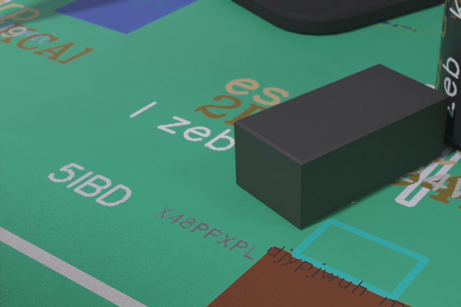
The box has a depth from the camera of 25 cm.
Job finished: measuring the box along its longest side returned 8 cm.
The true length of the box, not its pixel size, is 8 cm.
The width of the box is 4 cm.
